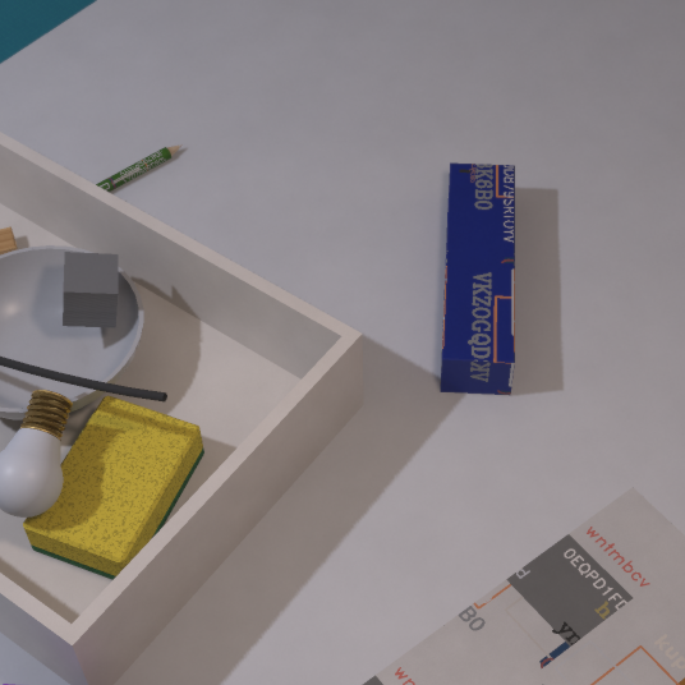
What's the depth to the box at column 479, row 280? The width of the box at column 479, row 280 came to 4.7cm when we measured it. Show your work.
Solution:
Real span ≈ 4.7 cm (your figure)
Edges: (444, 277), (513, 280)
Span in the image = √((513 - 444)² + (280 - 277)²) = 69 px
Focal length ≈ 1350 px
Distance = focal length × real span / span in the image = 1350 × 4.7 / 69 = 92.0 cm
